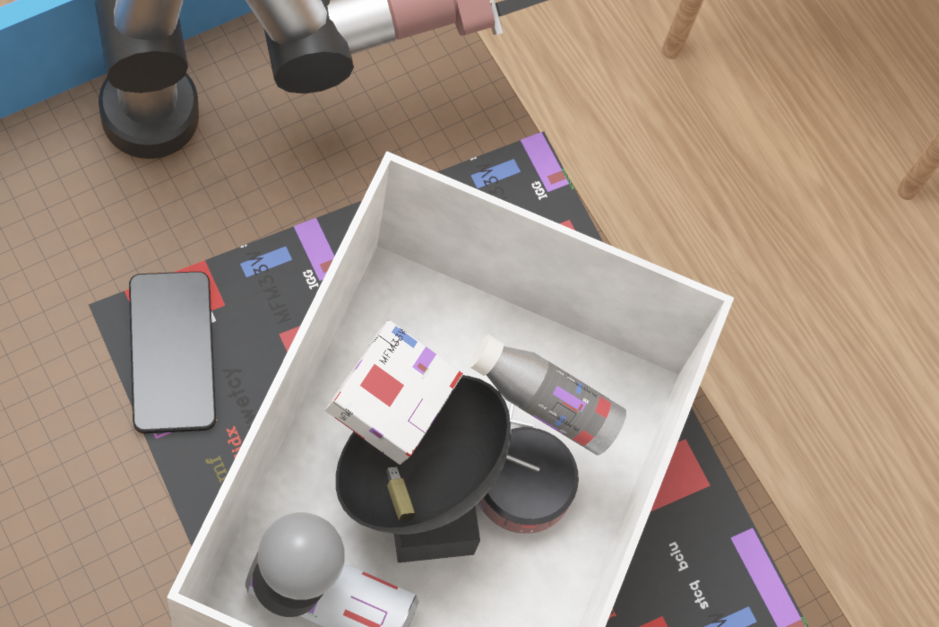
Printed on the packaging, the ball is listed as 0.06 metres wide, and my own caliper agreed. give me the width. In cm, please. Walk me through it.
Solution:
Physical span ≈ 6.0 cm, as given
So the width is 6.0 cm.
